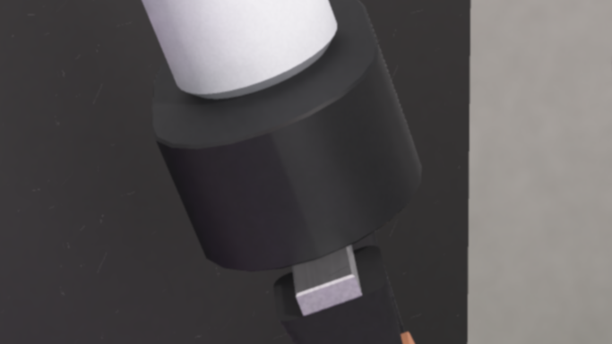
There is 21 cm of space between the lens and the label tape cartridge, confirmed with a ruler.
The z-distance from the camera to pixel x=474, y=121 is 331 cm.
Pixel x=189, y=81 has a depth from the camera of 39 cm.
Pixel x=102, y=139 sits 81 cm from the camera.
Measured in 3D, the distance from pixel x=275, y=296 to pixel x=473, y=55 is 294 cm.
